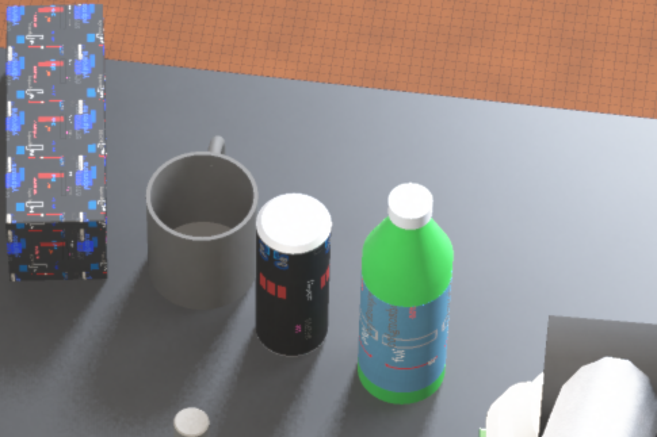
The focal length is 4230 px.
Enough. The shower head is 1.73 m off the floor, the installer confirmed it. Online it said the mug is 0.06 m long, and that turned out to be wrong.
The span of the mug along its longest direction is 0.12 m.
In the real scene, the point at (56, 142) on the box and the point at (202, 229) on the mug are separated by 0.13 m, point to point.
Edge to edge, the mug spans 0.08 m.
